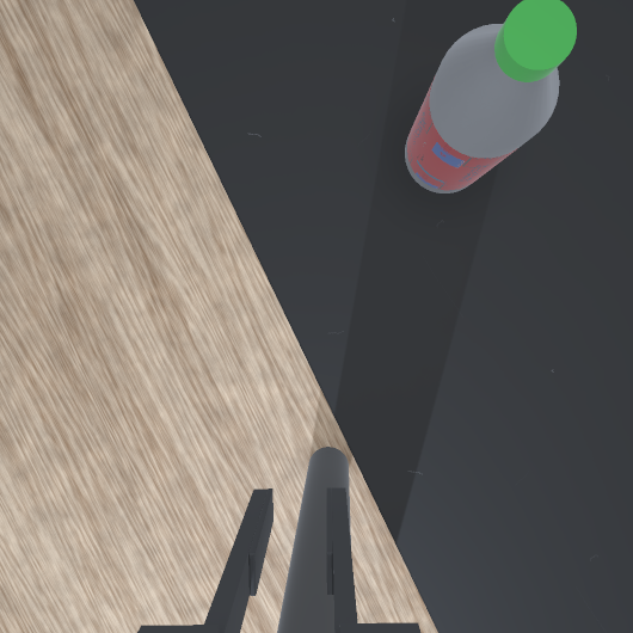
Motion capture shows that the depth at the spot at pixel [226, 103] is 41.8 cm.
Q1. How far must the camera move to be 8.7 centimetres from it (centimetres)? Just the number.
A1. 33.1

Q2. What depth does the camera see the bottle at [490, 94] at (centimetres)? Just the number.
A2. 24.7

